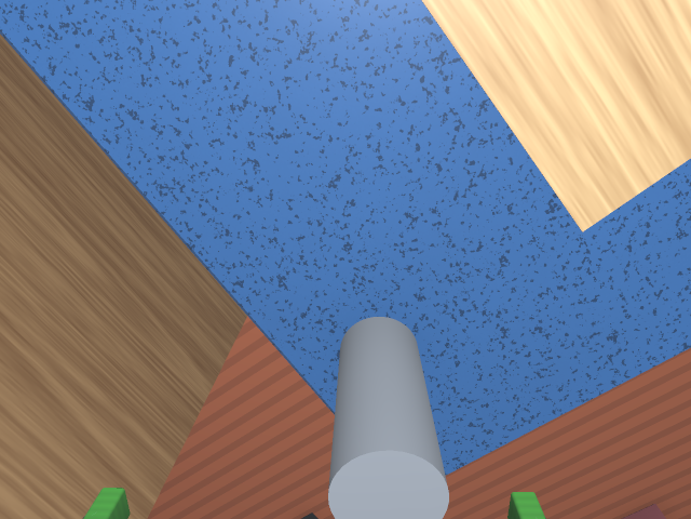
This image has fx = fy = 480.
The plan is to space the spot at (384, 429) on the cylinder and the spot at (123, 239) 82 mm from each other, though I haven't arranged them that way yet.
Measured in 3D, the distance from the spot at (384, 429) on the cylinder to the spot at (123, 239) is 552 mm.
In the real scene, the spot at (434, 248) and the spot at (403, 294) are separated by 22 mm, point to point.
